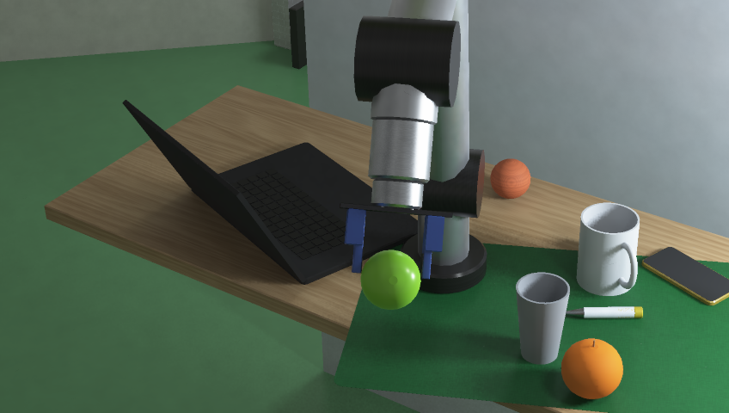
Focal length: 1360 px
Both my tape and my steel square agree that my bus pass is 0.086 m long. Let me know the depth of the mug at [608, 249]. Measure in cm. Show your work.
Real span ≈ 13.9 cm
Endpoints: (606, 295), (609, 203)
Span in pixels = √((609 - 606)² + (295 - 203)²) = 92 px
Depth = focal length · real span / span in pixels = 1360 · 13.9 / 92 = 205.5 cm
